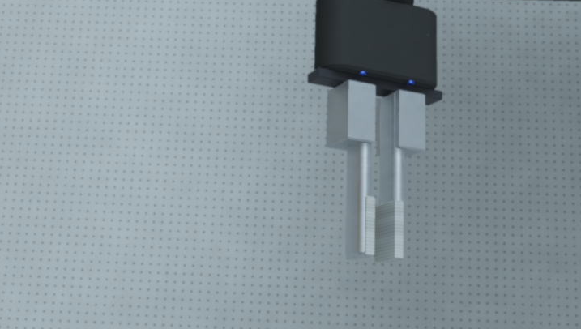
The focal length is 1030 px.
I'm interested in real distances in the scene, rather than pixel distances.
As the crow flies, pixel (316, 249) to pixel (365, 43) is 72.3 cm.
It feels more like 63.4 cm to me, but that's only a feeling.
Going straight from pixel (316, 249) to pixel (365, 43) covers 72.3 cm.
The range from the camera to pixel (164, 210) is 133.4 cm.
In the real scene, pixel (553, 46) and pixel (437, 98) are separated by 78.7 cm, point to point.
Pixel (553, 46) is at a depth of 137.8 cm.
